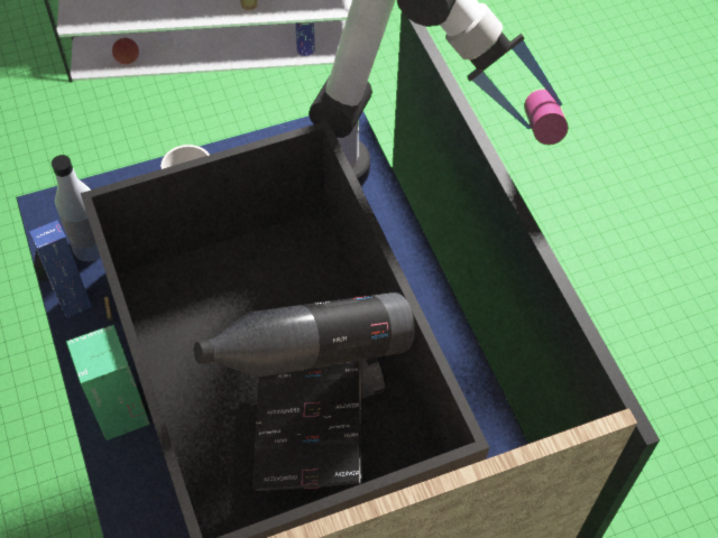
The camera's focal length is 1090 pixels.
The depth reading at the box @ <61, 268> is 1.67m.
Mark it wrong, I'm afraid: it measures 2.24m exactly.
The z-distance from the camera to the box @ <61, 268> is 2.24m.
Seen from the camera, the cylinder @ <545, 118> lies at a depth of 2.12m.
